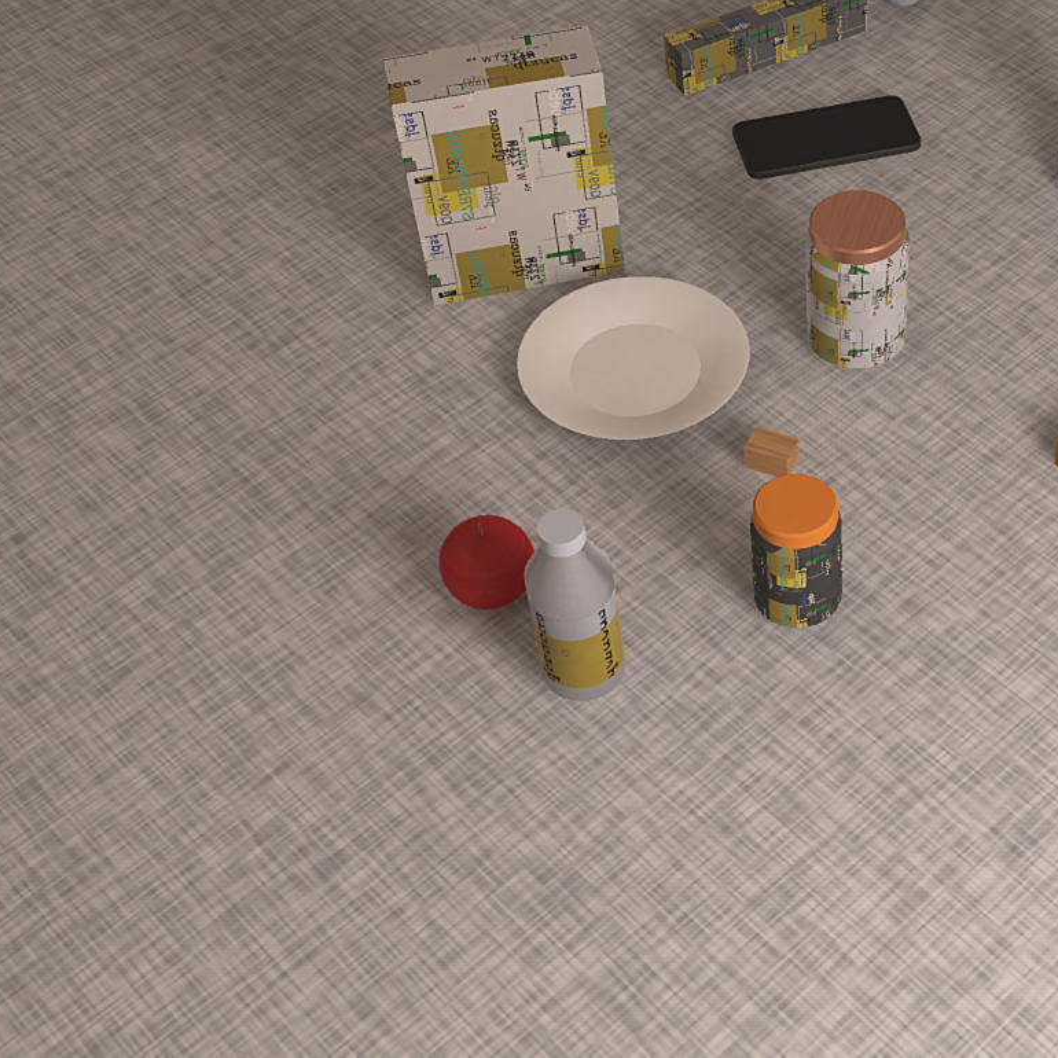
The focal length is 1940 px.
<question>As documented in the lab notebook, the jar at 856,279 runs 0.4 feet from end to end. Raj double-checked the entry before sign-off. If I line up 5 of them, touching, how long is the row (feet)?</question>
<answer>2 feet.</answer>
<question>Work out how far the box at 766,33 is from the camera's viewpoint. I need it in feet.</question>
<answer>Around 5.1 feet.</answer>
